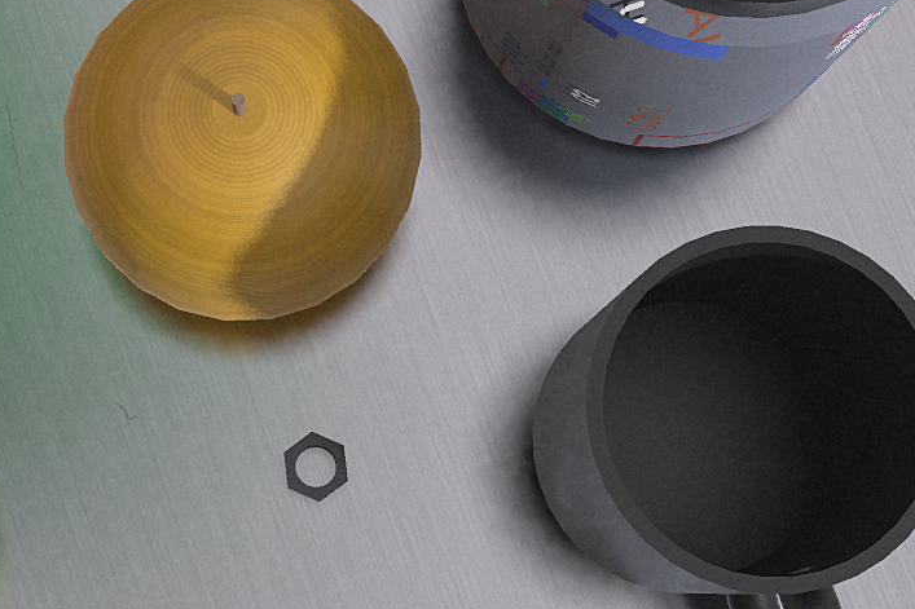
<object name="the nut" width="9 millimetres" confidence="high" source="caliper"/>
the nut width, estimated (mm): 9
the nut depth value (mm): 377
